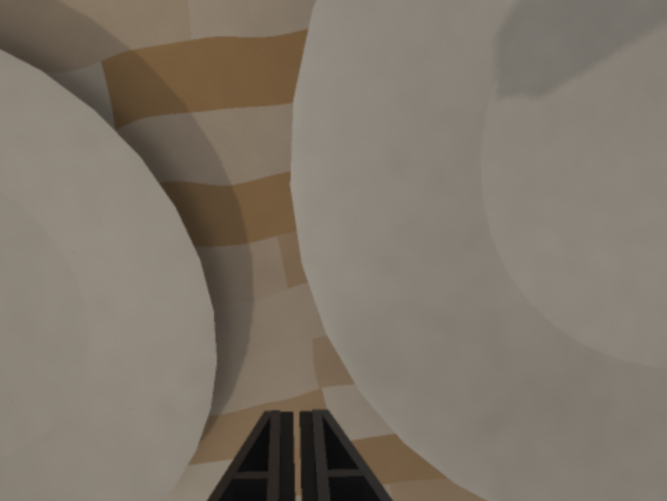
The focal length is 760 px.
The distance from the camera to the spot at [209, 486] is 24.9 cm.
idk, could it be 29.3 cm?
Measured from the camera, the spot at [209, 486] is 24.9 cm away.
